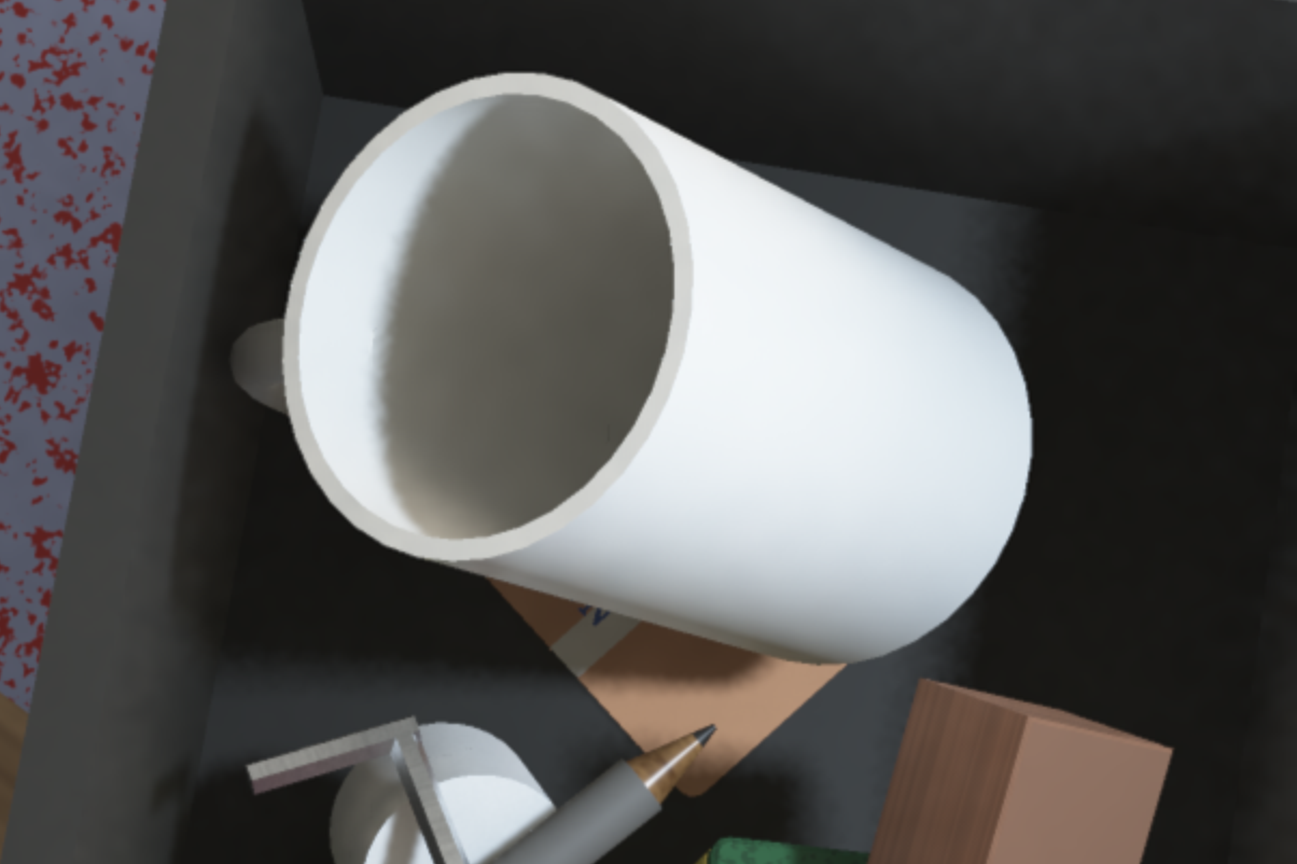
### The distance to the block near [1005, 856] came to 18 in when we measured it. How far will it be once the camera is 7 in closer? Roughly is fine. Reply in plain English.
That would be 11 in.

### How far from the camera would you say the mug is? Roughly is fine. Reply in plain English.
The range from the camera to the mug is 20 in.

